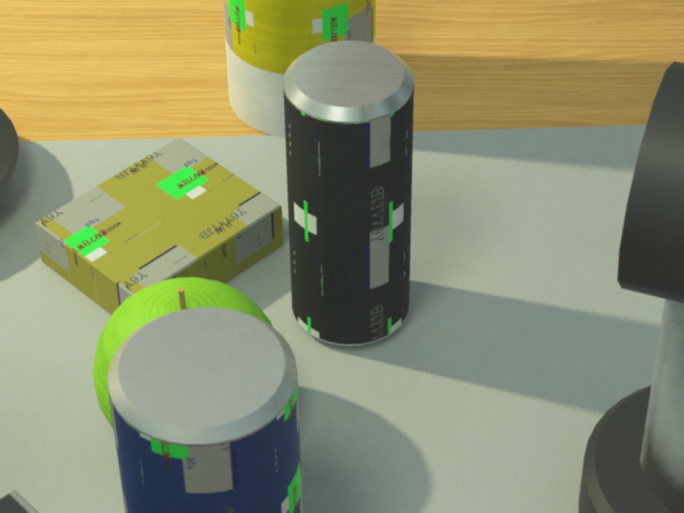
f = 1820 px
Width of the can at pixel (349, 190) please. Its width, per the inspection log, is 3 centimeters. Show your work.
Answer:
Actual size: about 3.0 cm (from the question)
No estimate is needed, so the answer is 3.0 cm.
